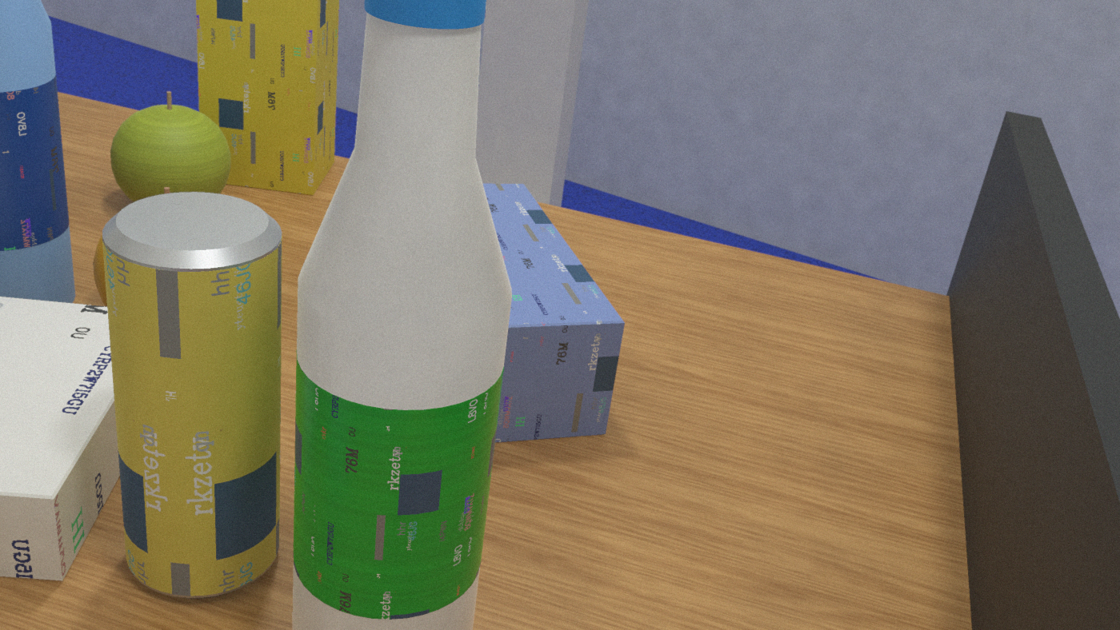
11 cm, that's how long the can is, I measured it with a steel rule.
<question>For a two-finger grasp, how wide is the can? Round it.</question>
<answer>4 cm.</answer>
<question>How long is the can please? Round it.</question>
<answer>11 cm.</answer>
